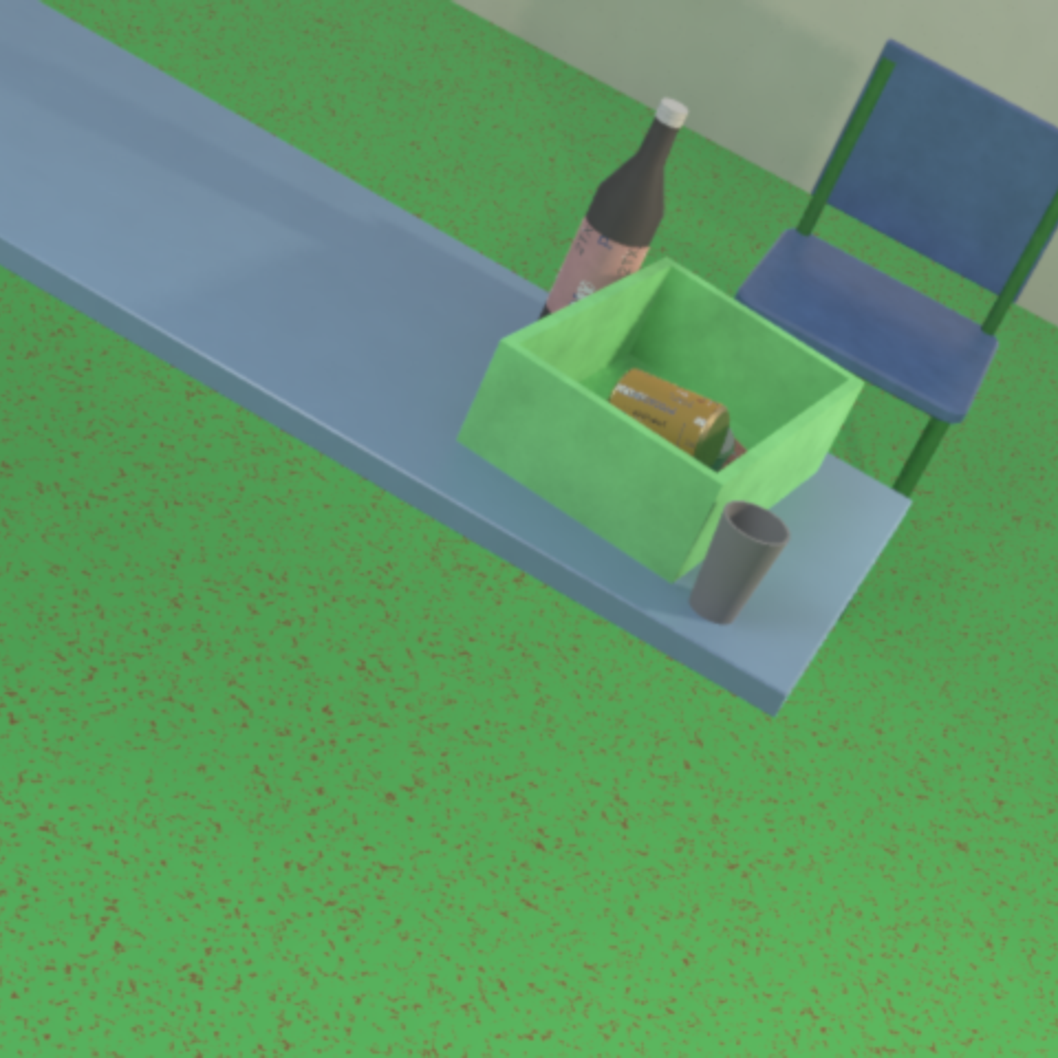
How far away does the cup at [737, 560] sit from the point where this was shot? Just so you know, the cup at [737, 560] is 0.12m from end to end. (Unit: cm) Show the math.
Physical size: about 12.0 cm, as given
Opposite edges: (708, 620), (764, 507)
Size in the image = sqrt((764 - 708)^2 + (620 - 507)^2) = 126 px
Focal length: about 2470 px
Depth = focal length * physical size / size in the image = 2470 * 12.0 / 126 = 235.2 cm
